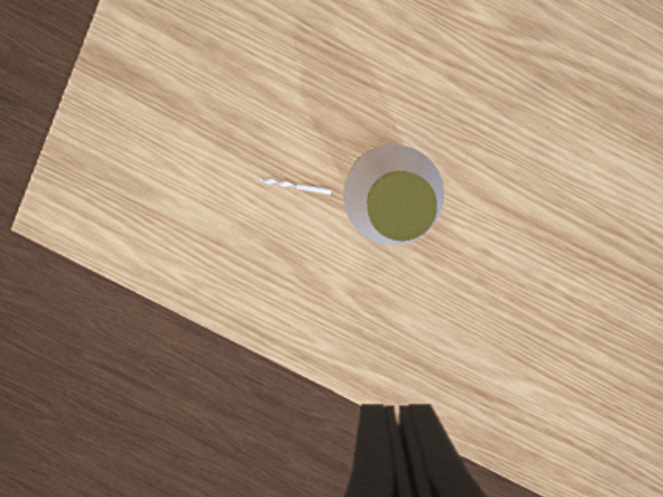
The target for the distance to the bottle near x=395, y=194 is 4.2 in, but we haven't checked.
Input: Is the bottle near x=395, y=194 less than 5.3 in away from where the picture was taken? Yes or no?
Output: no
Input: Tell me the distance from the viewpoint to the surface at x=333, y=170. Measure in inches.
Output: 13.5
